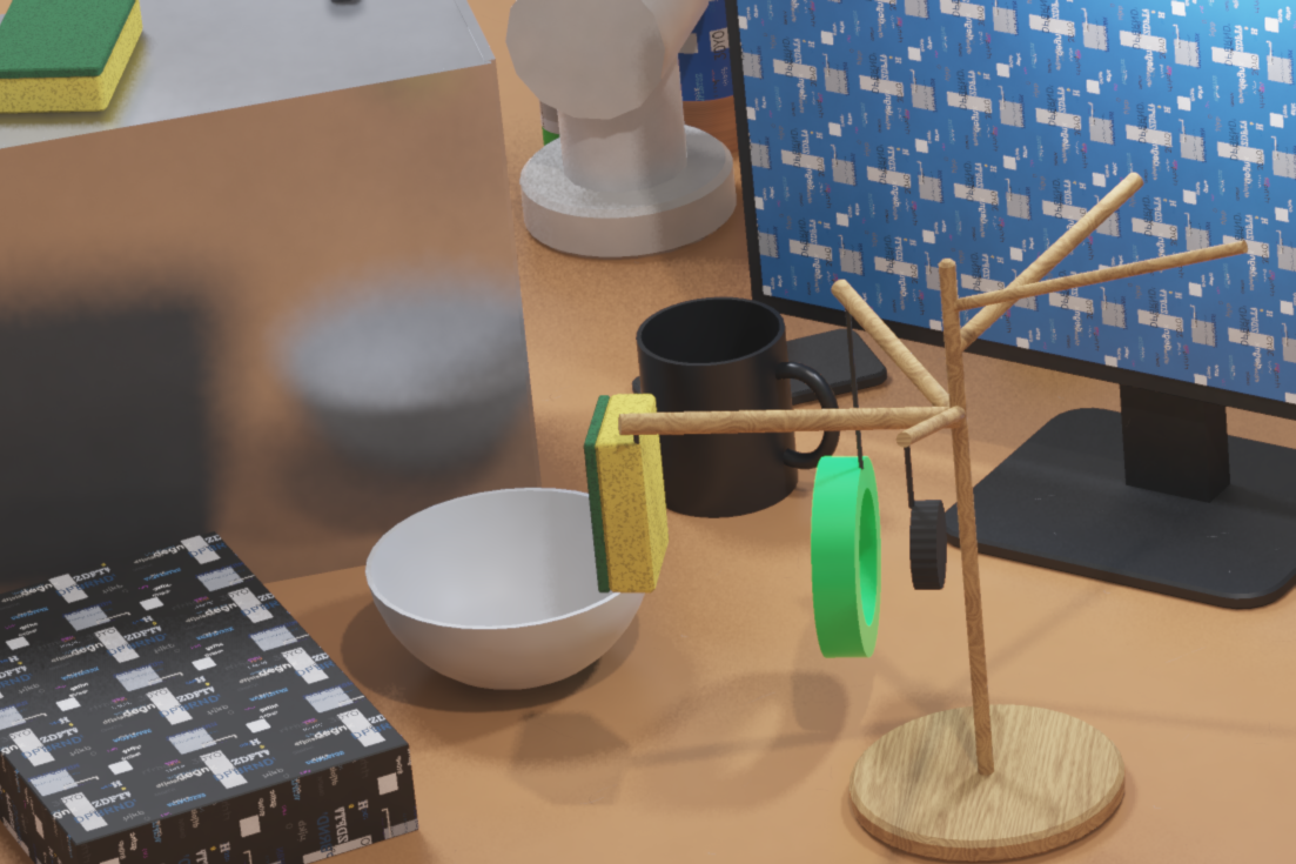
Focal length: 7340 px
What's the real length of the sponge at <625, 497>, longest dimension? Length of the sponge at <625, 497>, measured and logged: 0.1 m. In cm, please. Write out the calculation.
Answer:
Actual size: about 10.0 cm (your figure)
Answer: 10.0 cm
